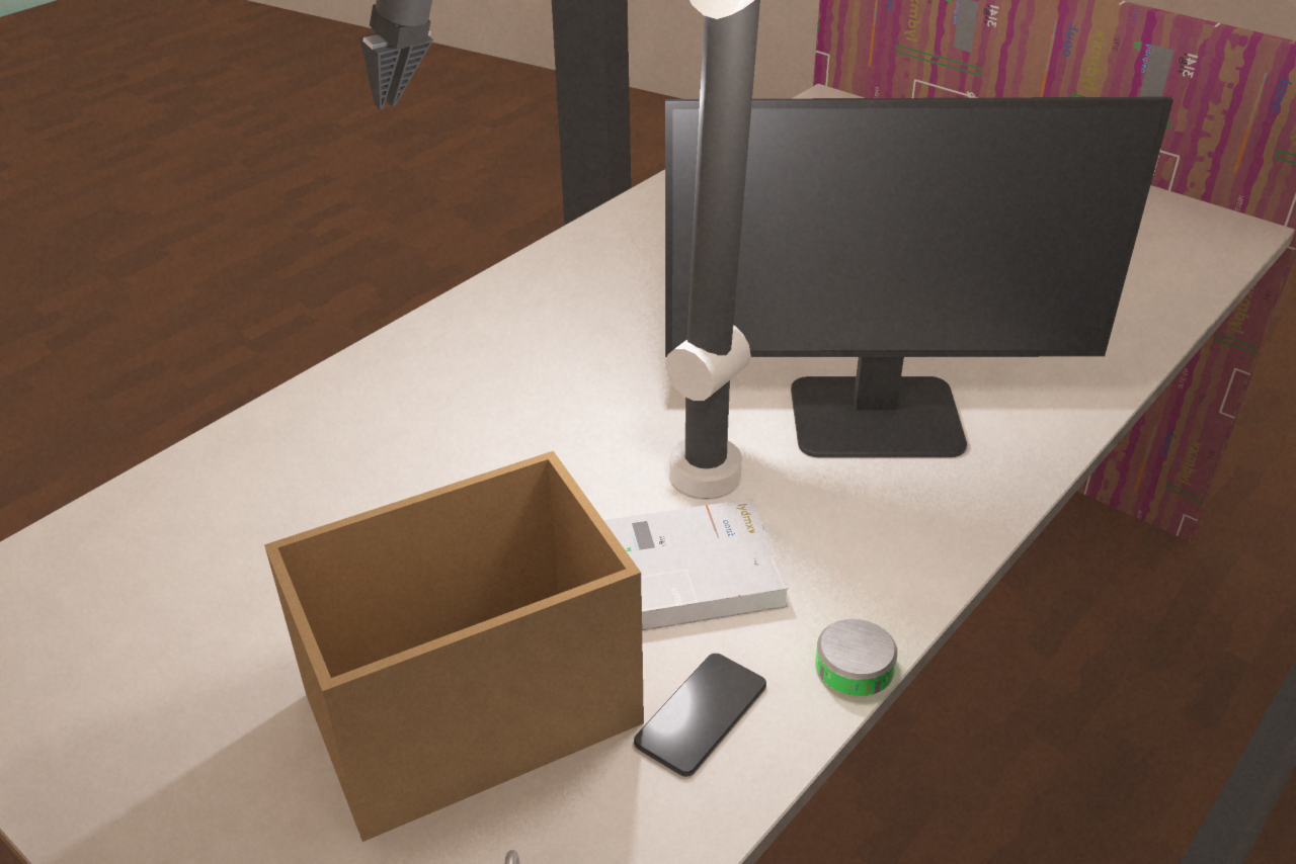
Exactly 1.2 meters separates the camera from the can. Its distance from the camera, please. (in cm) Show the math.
Depth = 120.0 cm (from the question)
So the depth is 120.0 cm.
